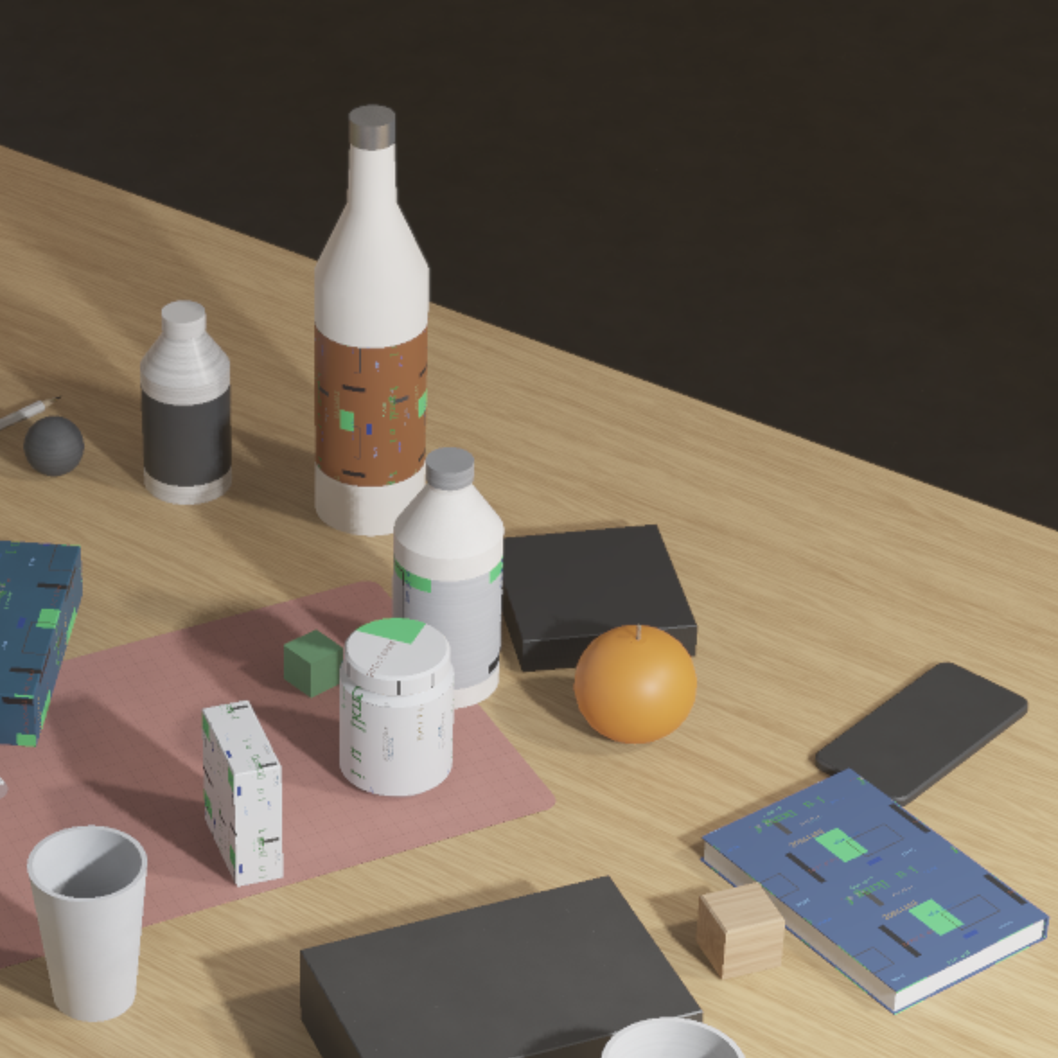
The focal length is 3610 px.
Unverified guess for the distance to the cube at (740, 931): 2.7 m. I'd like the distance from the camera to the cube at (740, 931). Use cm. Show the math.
Physical size: about 5.2 cm
Edges: (698, 940), (783, 920)
Size in pixels = sqrt((783 - 698)^2 + (940 - 920)^2) = 87 px
Depth = focal length * physical size / size in pixels = 3610 * 5.2 / 87 = 215.8 cm
